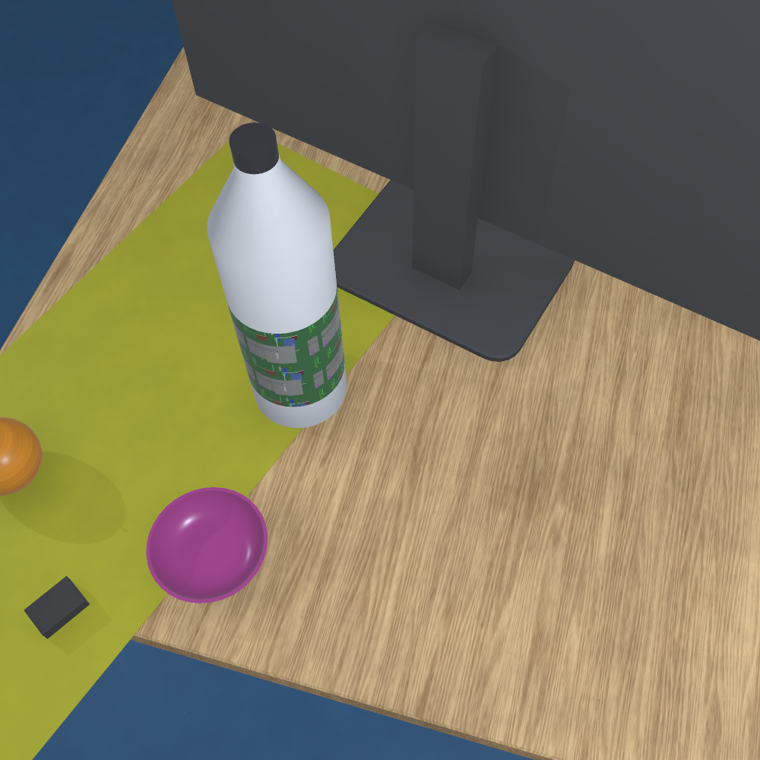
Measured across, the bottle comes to 9cm.
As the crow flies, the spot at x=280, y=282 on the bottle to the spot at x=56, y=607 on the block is 33cm.
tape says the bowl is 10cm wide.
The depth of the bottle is 61cm.
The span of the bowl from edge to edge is 10cm.
